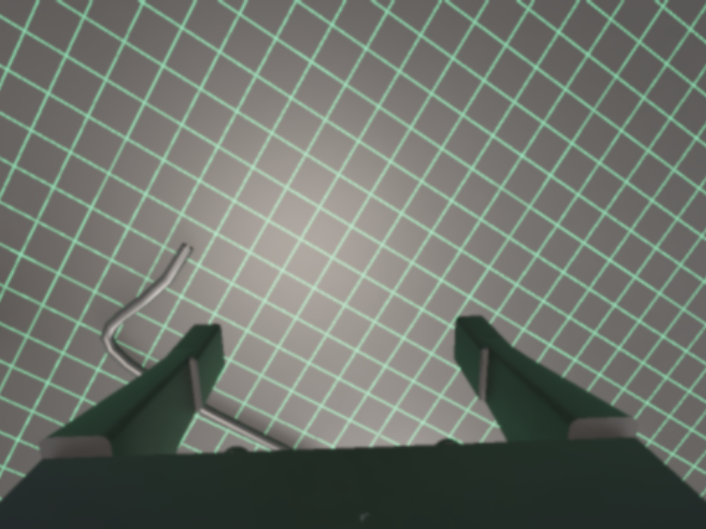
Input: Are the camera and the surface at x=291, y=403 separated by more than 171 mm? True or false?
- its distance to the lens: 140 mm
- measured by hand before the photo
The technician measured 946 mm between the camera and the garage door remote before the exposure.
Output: False
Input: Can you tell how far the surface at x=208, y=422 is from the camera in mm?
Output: 138 mm from the camera.
